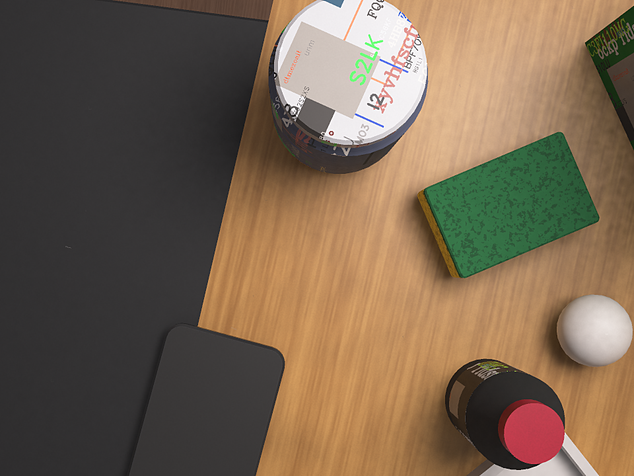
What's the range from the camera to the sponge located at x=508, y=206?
53 centimeters

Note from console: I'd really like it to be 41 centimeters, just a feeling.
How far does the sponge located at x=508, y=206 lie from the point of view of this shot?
53 centimeters

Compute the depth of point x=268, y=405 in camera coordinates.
55 centimeters

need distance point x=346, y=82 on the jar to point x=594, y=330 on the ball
21 centimeters

